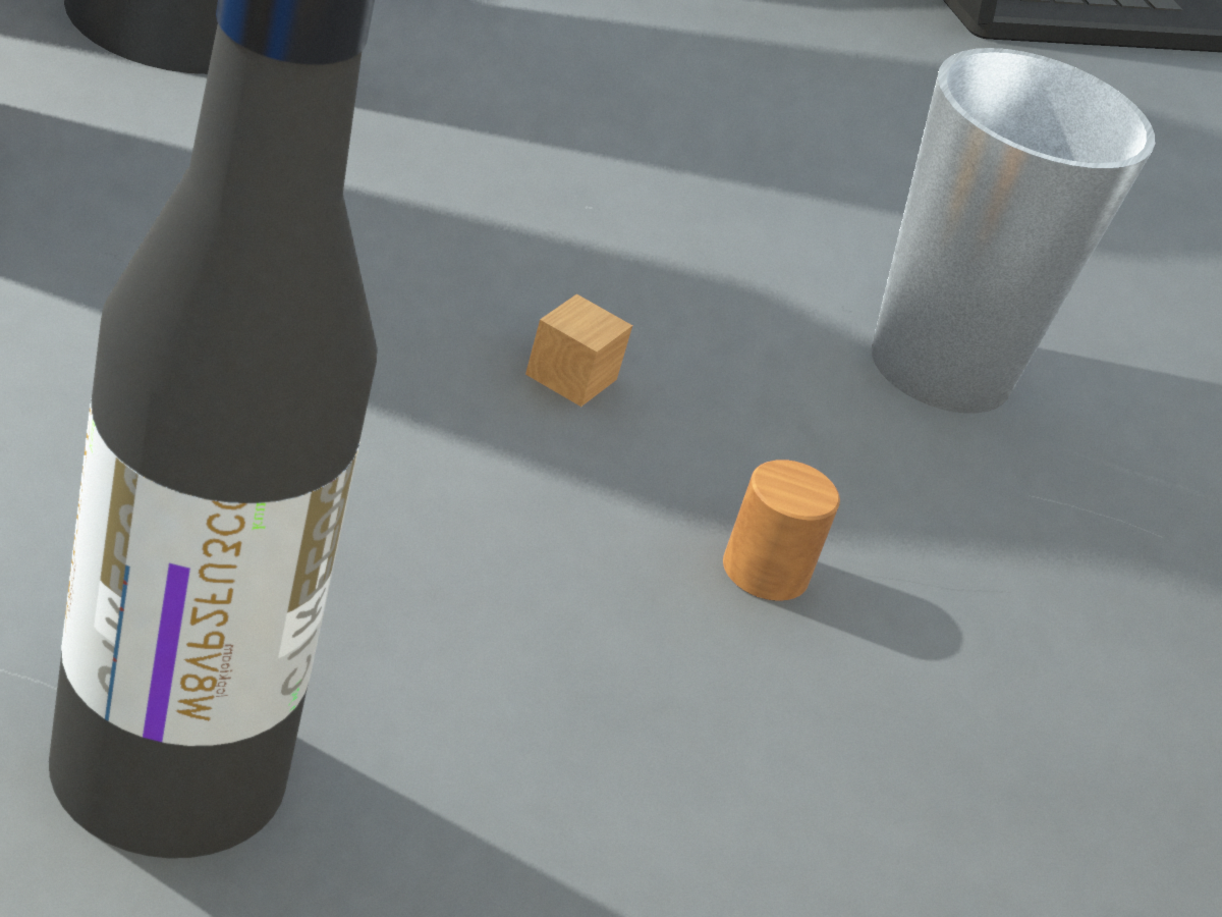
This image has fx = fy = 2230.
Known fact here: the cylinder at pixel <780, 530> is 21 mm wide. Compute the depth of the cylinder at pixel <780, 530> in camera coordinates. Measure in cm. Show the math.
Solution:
Physical span = 2.1 cm, as given
Endpoints: (738, 515), (823, 545)
Apparent span = sqrt((823 - 738)^2 + (545 - 515)^2) = 90 px
Distance from the camera = focal length * physical span / apparent span = 2230 * 2.1 / 90 = 52.0 cm
